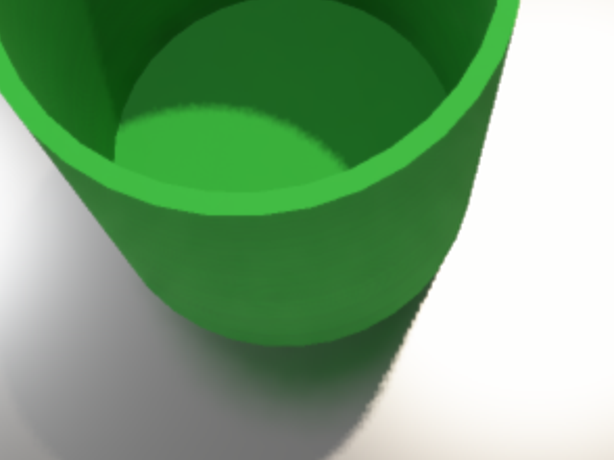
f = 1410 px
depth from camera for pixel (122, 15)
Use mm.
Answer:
Along the camera's viewing axis, pixel (122, 15) is 255 mm out.
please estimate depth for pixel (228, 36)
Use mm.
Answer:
Along the camera's viewing axis, pixel (228, 36) is 283 mm out.
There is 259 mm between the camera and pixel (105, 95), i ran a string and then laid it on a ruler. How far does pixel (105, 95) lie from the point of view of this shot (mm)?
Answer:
The depth of pixel (105, 95) is 259 mm.
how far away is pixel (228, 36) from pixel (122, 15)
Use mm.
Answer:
Taking depth into account, pixel (122, 15) and pixel (228, 36) are 32 mm apart.
